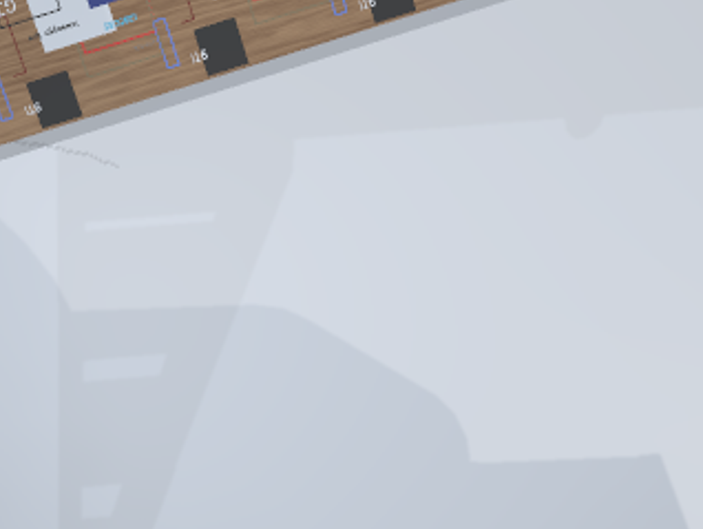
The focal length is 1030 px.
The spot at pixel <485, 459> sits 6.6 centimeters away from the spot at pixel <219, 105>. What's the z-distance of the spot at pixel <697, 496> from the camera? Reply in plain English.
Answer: 16.1 centimeters from the camera.
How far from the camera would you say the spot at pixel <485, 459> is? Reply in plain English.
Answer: The depth is 15.7 centimeters.
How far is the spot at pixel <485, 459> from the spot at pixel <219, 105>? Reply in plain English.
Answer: Straight line: 6.6 centimeters.
